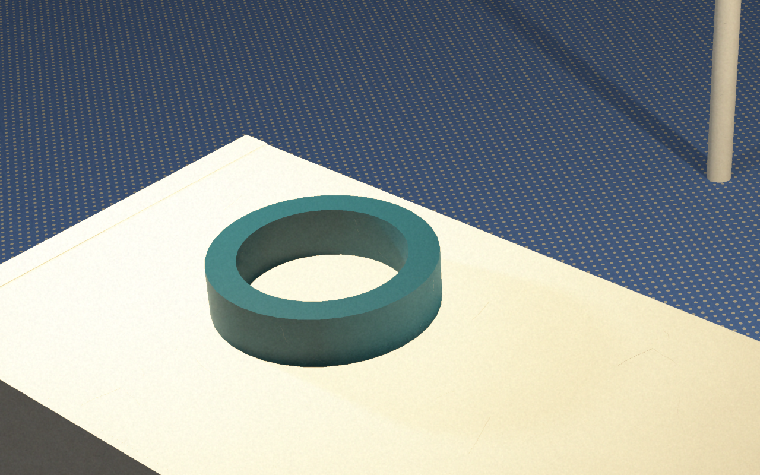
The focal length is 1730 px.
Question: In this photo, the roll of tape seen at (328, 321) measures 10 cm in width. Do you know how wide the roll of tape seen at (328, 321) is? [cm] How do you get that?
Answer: Physical span ≈ 10.0 cm (from the question)
So the width is 10.0 cm.
